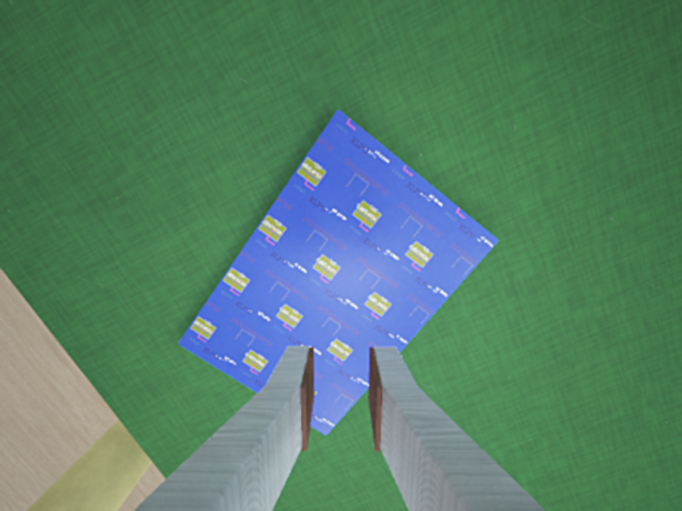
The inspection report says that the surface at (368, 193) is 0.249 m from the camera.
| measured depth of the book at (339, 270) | 0.265 m |
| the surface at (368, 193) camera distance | 0.249 m |
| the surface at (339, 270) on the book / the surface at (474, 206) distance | 0.15 m |
